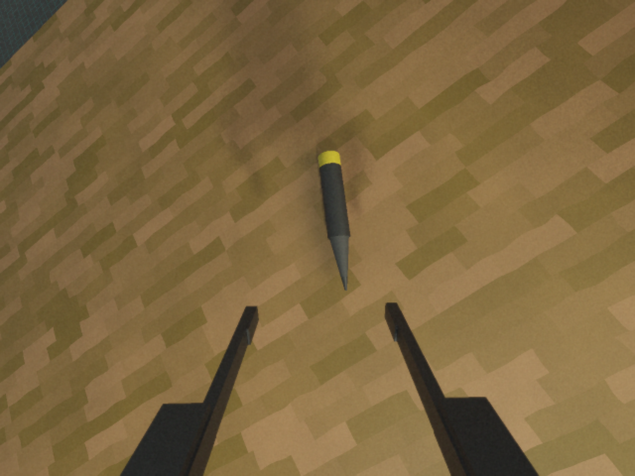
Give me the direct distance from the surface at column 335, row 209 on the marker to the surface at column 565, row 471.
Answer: 21cm
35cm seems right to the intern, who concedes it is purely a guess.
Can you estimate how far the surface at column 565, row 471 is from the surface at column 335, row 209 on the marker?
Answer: 21cm
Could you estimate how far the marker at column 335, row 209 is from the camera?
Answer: 21cm
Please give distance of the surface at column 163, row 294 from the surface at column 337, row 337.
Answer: 17cm
